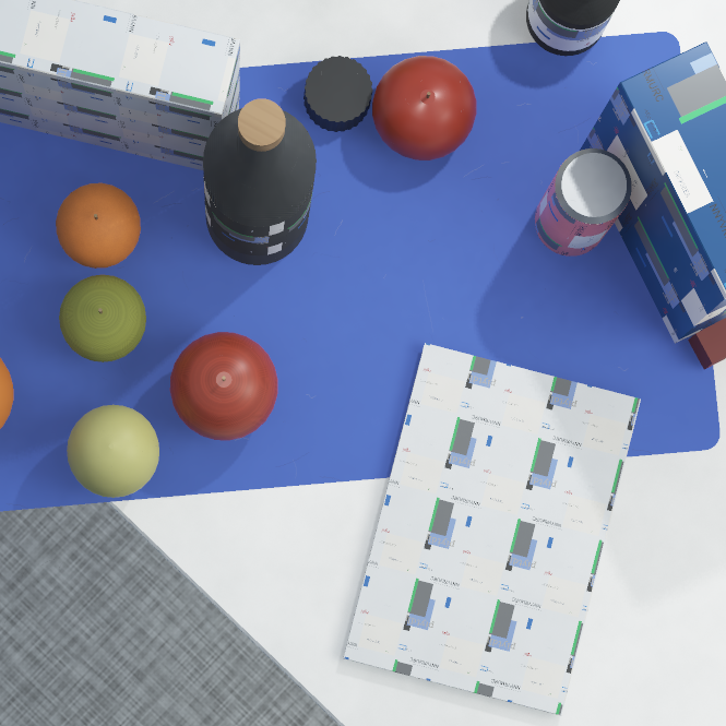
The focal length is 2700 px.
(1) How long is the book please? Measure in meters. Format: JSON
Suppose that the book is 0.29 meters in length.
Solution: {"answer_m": 0.29}
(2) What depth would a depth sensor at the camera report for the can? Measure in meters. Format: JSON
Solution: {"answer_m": 2.27}
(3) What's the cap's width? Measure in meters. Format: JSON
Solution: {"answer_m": 0.06}
